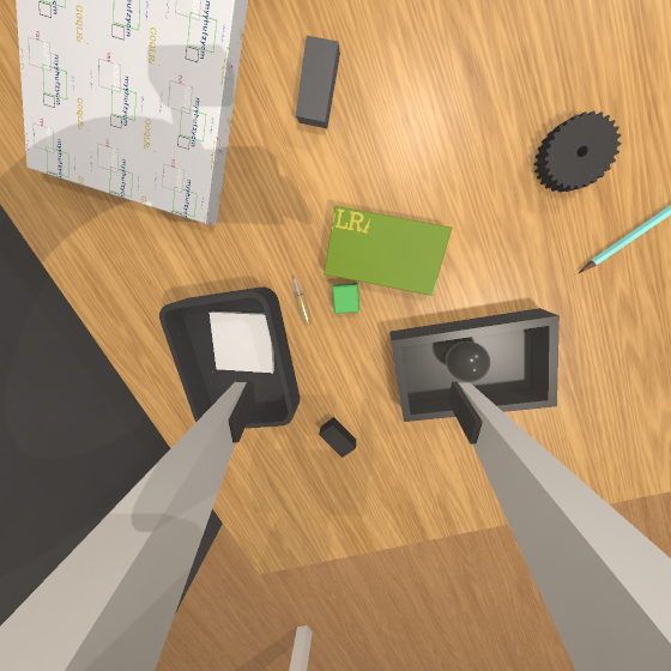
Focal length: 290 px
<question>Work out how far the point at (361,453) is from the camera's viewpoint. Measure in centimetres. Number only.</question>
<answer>35.5</answer>
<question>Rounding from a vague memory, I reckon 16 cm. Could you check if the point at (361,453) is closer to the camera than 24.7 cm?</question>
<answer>Nope</answer>
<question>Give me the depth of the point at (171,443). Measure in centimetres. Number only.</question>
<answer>38.6</answer>
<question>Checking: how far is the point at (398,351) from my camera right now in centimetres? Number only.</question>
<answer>27.7</answer>
